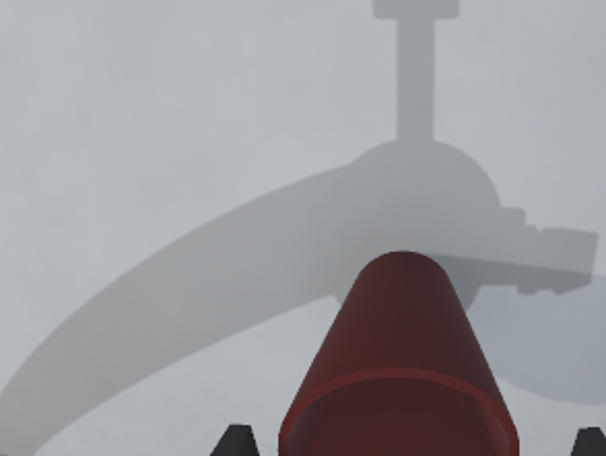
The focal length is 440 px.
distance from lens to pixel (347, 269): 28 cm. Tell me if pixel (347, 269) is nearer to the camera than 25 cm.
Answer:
No.
